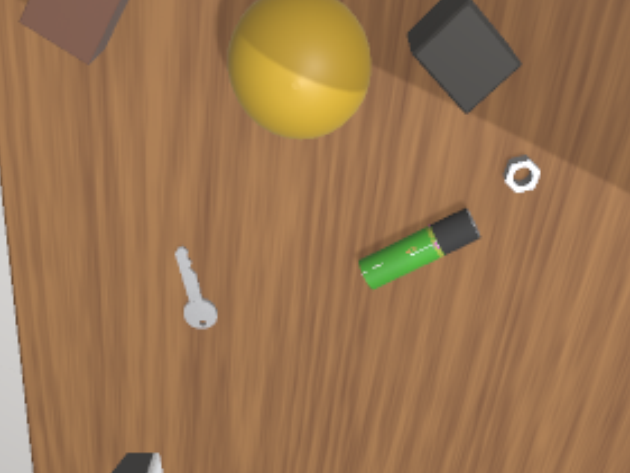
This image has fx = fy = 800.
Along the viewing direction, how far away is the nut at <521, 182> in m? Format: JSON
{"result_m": 0.421}
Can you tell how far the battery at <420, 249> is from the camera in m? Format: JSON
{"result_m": 0.425}
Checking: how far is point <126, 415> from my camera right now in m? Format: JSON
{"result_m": 0.502}
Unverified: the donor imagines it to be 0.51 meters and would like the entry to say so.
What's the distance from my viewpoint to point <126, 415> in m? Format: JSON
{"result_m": 0.502}
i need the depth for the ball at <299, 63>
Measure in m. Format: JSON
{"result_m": 0.34}
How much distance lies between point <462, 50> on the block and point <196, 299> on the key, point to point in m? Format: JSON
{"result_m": 0.204}
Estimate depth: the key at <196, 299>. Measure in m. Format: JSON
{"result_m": 0.46}
